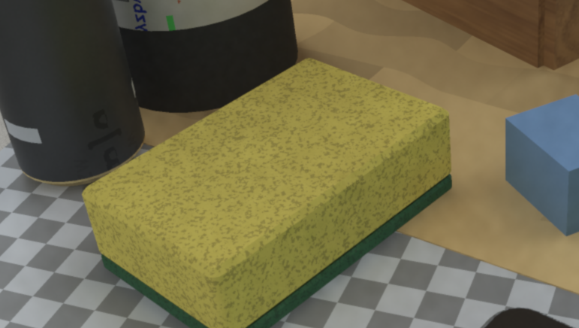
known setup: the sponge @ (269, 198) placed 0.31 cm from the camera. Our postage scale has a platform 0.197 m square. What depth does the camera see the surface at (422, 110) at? approximately 0.339 m
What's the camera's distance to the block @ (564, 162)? approximately 0.315 m
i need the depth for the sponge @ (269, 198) 0.31 cm can't be right. It looks like about 0.308 m.
